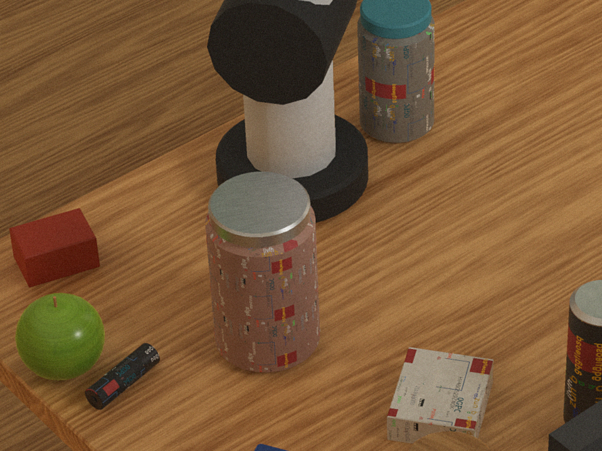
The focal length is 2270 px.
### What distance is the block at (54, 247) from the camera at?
1.98 metres.

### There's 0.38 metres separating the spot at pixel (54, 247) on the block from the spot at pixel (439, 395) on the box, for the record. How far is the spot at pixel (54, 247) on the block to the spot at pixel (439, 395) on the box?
0.38 metres.

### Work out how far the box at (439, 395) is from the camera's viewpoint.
1.85 metres.

